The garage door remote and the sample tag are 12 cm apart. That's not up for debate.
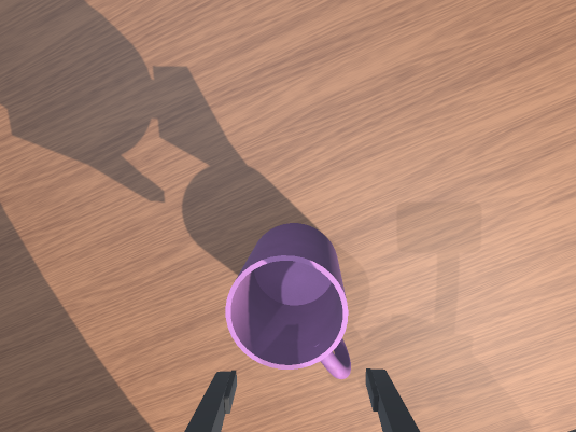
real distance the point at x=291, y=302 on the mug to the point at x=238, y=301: 7.5 cm
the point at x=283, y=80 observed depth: 28 cm
